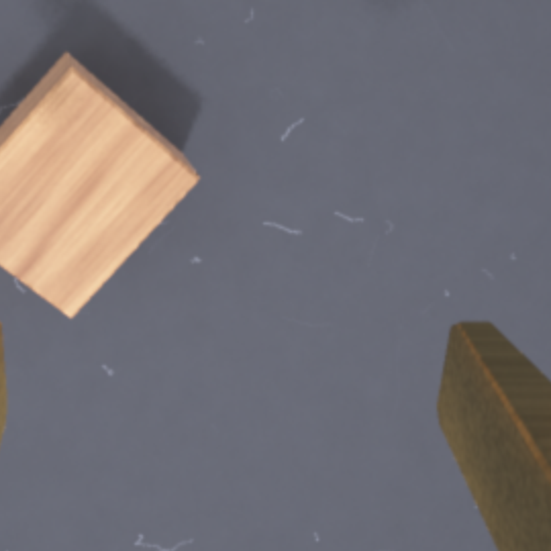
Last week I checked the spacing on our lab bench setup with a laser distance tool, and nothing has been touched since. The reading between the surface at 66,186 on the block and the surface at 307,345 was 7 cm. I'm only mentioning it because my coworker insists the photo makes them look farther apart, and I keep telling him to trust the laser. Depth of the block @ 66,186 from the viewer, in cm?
14 cm

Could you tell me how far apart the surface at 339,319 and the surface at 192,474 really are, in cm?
5 cm

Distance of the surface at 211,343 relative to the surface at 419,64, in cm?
7 cm

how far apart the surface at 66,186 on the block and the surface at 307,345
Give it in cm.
7 cm

